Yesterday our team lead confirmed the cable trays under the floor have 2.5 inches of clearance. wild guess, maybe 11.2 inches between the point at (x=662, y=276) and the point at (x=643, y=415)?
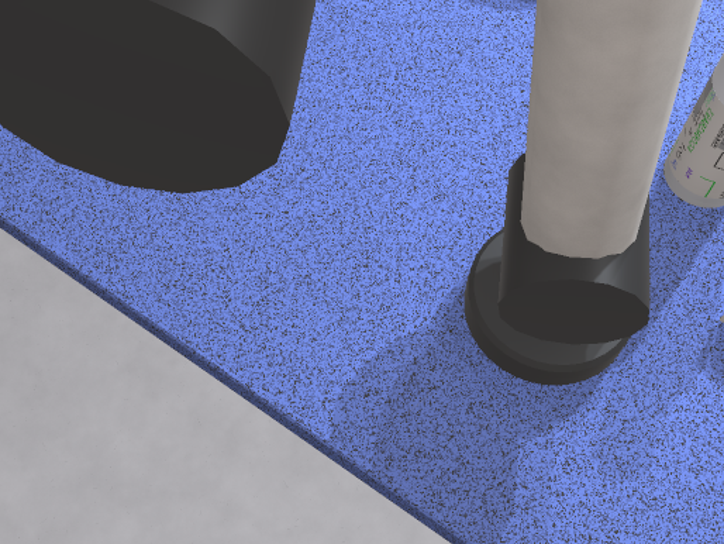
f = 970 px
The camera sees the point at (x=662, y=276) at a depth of 30.6 inches.
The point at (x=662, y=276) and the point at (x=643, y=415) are 4.7 inches apart.
